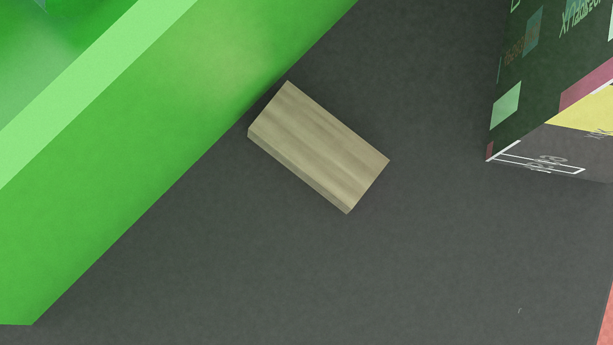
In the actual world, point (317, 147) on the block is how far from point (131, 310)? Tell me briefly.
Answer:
It's about 10.9cm.
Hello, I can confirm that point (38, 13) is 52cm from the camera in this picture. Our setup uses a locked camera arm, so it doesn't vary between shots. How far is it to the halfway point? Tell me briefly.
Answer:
Going by the figure you gave, it's 26cm.
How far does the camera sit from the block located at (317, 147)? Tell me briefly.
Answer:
It's 50.2cm away.
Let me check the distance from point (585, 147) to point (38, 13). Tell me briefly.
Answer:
26.7cm
